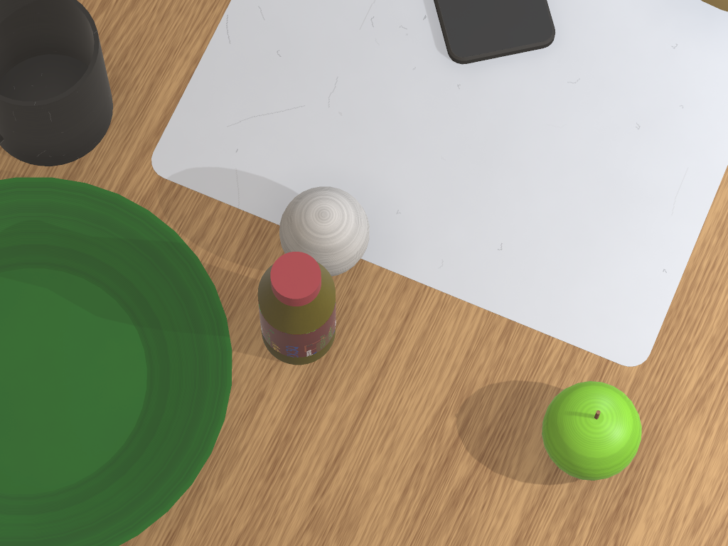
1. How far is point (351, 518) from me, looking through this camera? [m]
Around 1.38 m.
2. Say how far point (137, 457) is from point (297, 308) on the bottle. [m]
approx 0.14 m
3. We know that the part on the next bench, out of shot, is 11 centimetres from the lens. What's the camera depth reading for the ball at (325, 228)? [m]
About 1.39 m from the camera.
